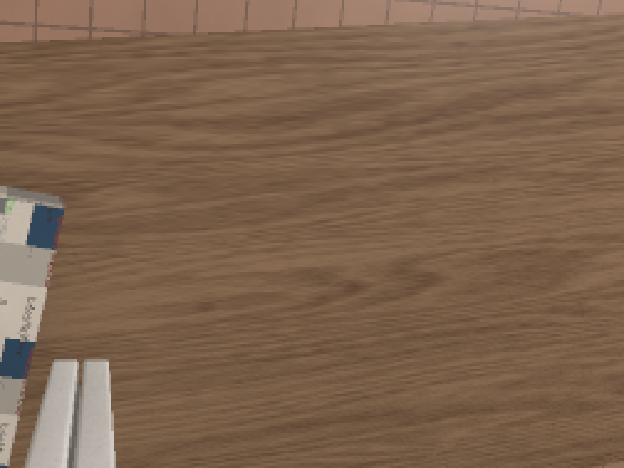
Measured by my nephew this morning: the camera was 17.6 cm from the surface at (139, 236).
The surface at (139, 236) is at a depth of 17.6 cm.
